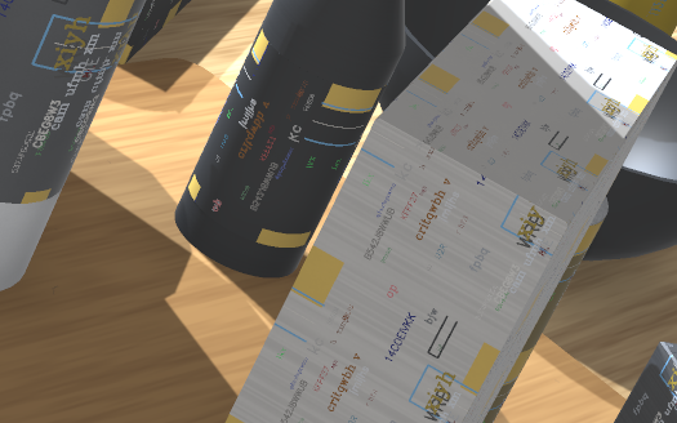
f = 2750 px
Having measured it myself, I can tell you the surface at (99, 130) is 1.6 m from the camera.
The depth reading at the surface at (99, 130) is 1.6 m.
